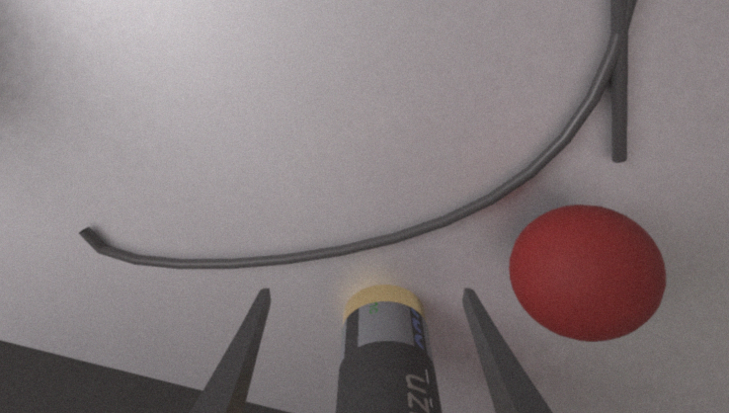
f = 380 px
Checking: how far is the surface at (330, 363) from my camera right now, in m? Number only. 0.278
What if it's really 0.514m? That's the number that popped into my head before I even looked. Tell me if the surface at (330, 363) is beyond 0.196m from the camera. yes
